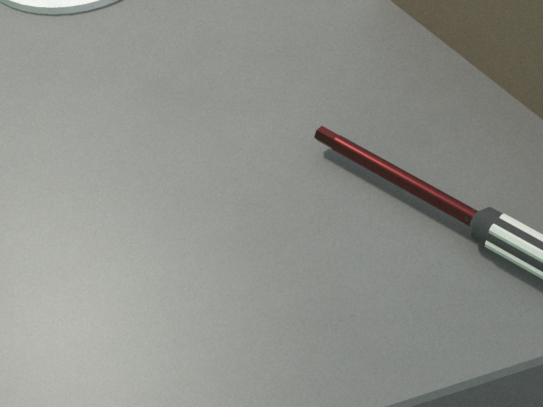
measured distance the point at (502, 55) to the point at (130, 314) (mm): 195
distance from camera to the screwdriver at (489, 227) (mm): 488
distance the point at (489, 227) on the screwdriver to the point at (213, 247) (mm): 108
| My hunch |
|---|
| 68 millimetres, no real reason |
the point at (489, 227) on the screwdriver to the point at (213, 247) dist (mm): 108
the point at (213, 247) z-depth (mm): 511
